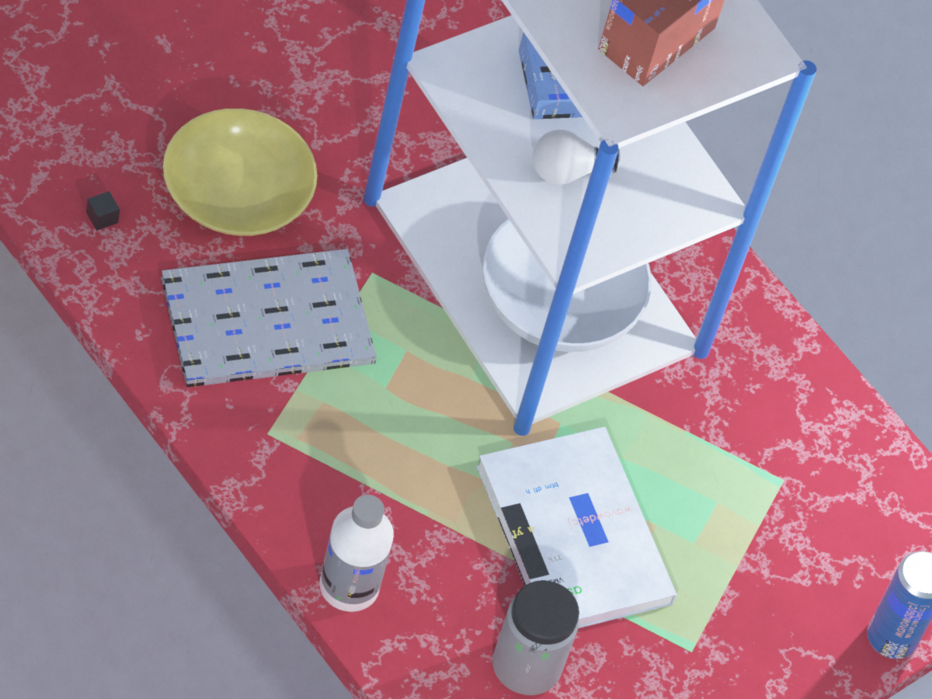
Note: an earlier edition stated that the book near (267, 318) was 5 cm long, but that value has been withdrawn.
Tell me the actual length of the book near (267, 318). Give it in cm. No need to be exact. 20 cm.
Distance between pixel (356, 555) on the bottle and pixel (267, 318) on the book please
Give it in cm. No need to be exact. 35 cm.
